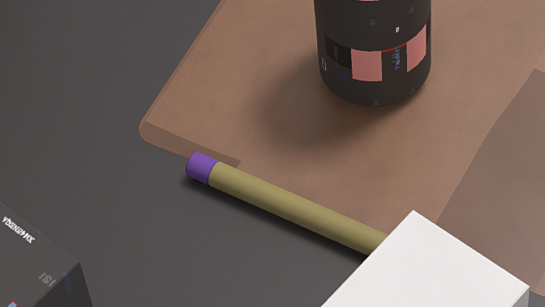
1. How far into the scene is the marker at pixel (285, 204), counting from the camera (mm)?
roughly 958 mm
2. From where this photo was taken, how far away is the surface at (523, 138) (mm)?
roughly 987 mm
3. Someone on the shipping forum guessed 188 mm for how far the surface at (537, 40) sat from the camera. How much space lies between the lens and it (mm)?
roughly 1023 mm
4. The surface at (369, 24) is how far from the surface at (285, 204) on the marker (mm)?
roughly 101 mm
